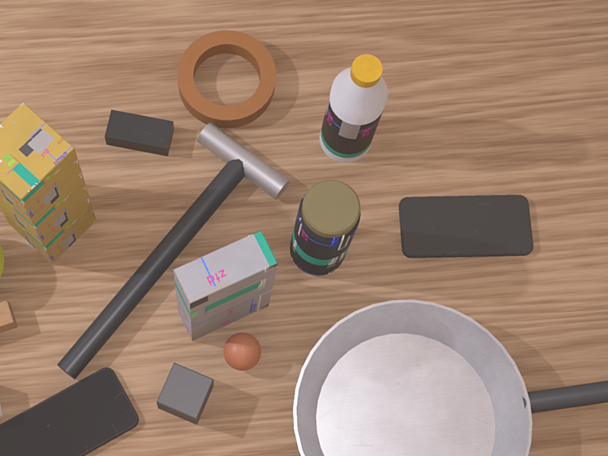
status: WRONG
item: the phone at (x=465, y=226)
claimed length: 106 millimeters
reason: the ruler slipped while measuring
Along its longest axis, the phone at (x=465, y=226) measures 143 millimeters.
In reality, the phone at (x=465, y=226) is 69 millimeters wide.
